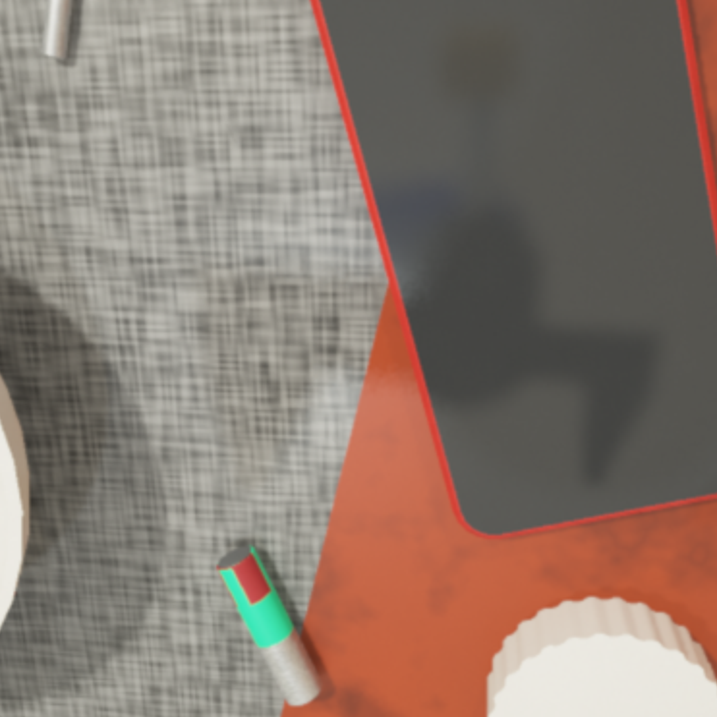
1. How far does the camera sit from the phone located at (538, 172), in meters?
It's 0.18 m away.
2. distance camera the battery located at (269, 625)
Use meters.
Around 0.22 m.
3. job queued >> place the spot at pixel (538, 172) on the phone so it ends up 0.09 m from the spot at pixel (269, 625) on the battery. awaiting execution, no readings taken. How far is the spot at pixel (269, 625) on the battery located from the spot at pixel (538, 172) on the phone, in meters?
Estimated: 0.13 m.
